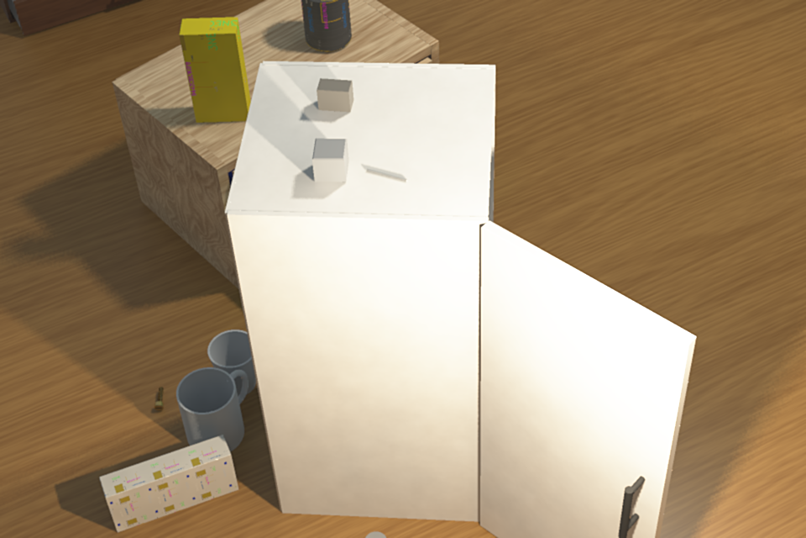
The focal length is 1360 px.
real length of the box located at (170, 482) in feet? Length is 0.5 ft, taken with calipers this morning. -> 0.5
